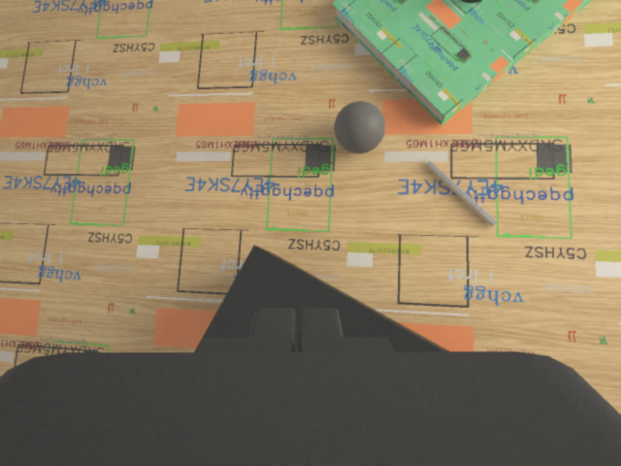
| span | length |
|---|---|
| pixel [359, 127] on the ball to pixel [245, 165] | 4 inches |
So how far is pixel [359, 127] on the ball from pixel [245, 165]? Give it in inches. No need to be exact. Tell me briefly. Straight line: 4 inches.
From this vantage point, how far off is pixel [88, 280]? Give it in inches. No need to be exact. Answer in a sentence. It's 14 inches away.
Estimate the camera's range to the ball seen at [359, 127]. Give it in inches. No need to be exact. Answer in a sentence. The camera is 12 inches from the ball seen at [359, 127].
